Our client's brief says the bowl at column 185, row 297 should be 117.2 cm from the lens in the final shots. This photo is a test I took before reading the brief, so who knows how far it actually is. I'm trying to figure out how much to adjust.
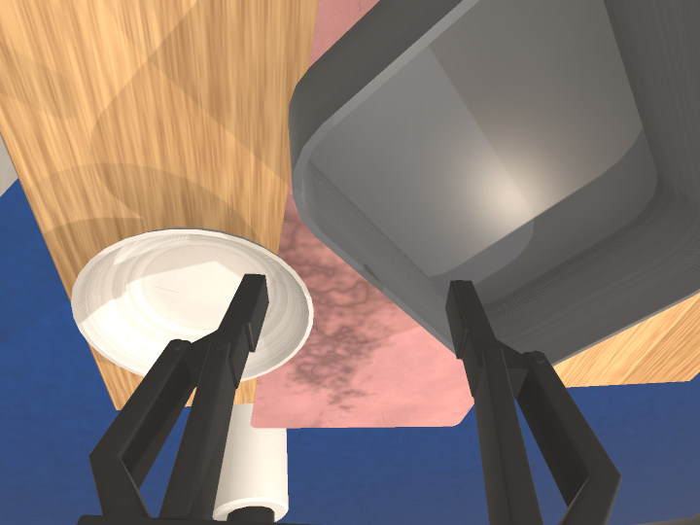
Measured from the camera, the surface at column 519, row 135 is 24 cm away.
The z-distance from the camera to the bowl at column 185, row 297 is 28.4 cm.
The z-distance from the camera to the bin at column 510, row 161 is 25.1 cm.
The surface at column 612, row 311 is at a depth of 27.3 cm.
